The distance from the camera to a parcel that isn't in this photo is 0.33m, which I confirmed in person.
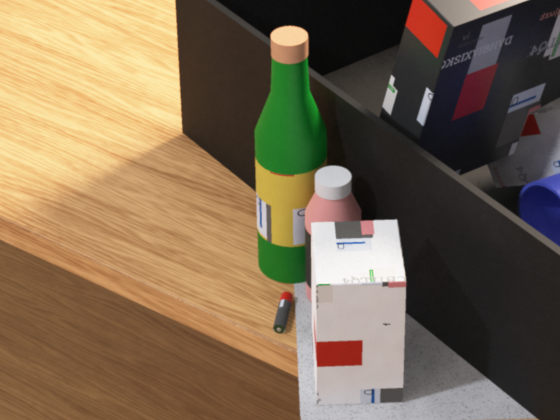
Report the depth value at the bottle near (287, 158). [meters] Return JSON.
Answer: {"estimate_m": 1.67}
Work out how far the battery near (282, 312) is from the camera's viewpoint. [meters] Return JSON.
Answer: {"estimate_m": 1.7}
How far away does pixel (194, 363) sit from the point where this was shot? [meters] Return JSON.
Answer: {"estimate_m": 2.86}
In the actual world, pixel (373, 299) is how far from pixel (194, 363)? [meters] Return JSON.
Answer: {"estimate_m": 1.33}
